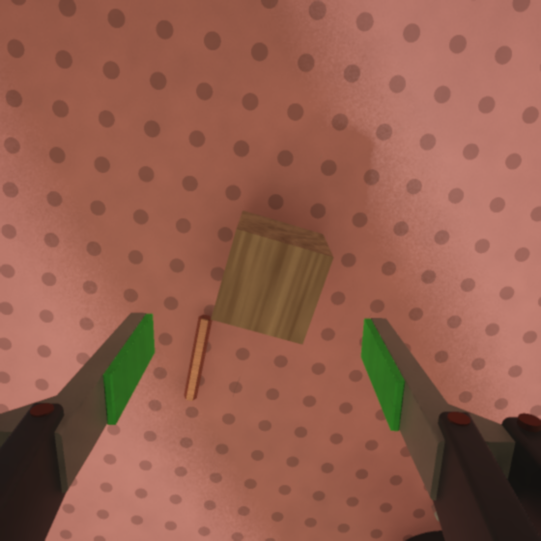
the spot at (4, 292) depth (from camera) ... 28.5 cm
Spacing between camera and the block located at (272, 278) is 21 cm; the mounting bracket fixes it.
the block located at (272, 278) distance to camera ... 21 cm
